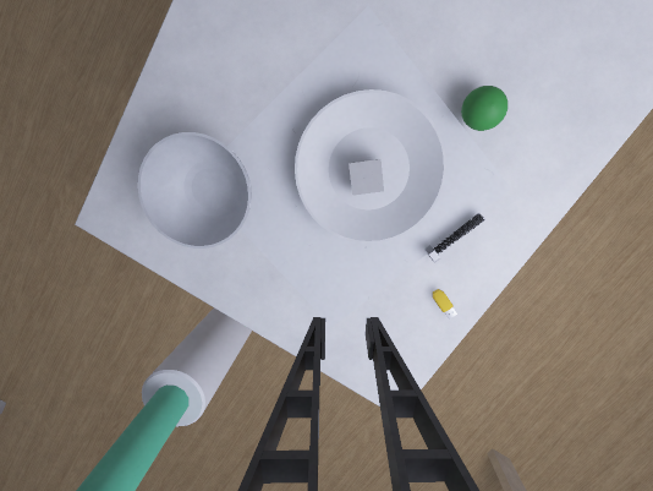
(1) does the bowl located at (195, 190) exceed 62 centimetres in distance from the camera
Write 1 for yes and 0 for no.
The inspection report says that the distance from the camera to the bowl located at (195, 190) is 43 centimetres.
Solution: 0
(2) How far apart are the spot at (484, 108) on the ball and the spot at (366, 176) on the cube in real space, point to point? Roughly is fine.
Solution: 14 centimetres
